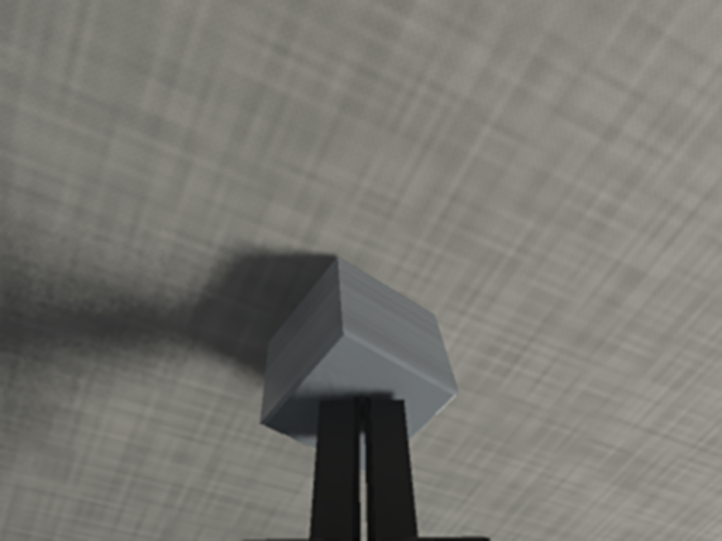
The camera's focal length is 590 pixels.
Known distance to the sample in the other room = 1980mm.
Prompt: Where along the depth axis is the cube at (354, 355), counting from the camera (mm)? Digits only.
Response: 126

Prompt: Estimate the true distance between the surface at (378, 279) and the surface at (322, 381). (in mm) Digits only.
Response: 37

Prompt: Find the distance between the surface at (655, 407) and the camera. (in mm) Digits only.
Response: 186

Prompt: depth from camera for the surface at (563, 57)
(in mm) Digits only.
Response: 129

